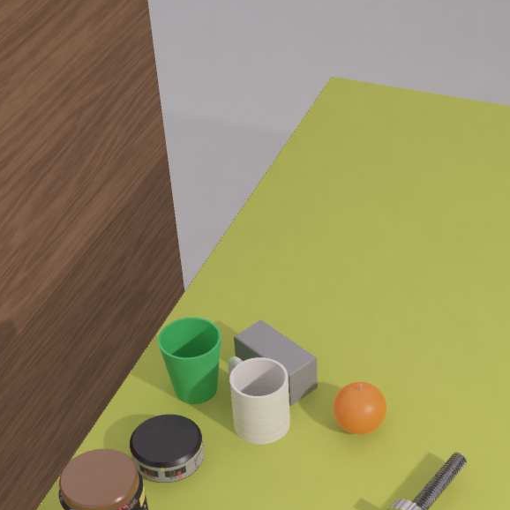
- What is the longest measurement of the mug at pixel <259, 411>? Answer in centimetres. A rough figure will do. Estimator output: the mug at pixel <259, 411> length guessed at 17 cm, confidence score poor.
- 10 cm.
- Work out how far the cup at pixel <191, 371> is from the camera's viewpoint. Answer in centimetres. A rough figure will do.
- 132 cm.
